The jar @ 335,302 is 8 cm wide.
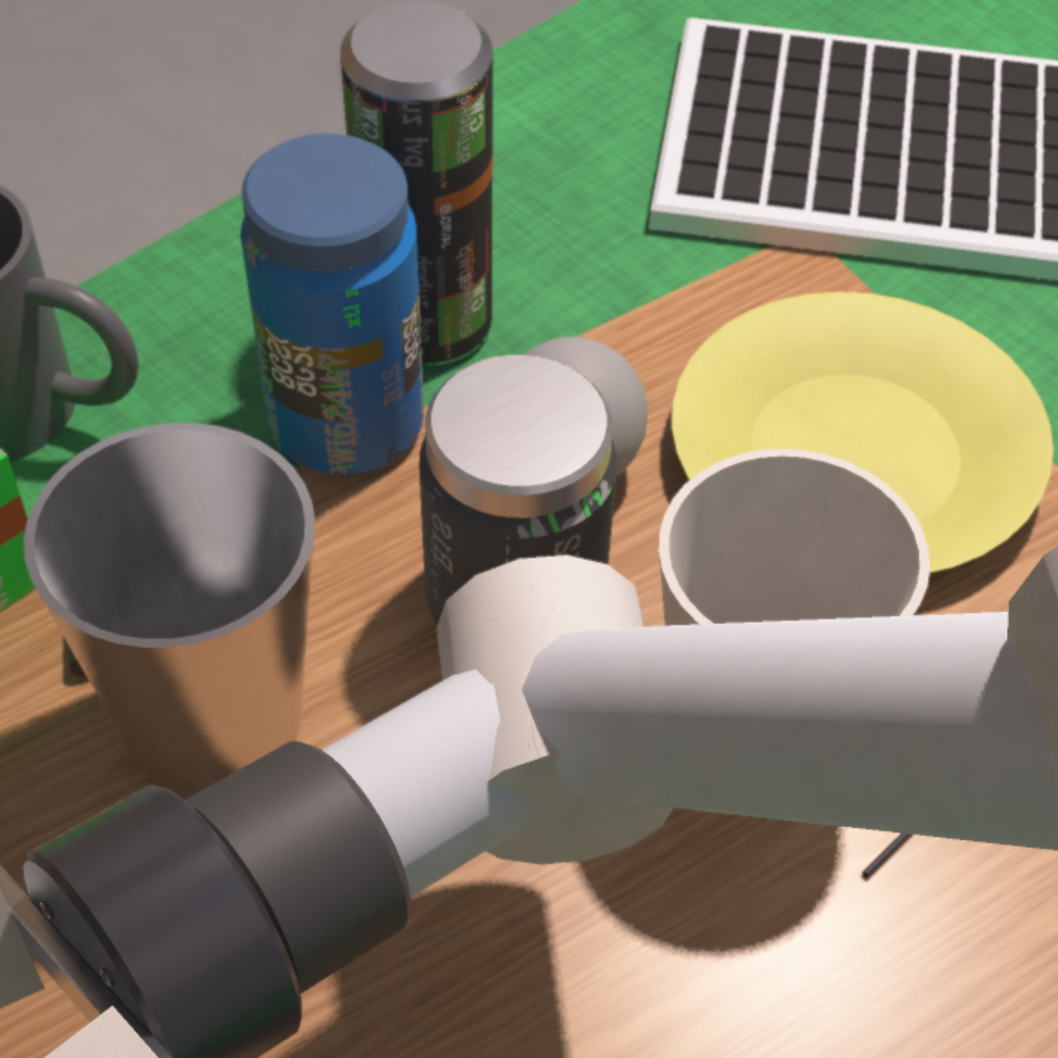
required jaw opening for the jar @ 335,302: 8 cm
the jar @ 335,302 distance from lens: 85 cm
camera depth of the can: 88 cm
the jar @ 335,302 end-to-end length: 17 cm
